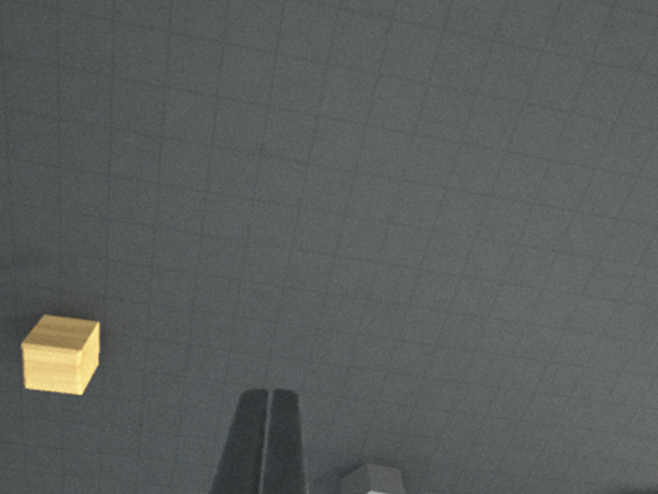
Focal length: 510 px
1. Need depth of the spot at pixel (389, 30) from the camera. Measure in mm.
approx. 175 millimetres
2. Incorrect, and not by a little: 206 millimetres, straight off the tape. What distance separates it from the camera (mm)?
206 millimetres
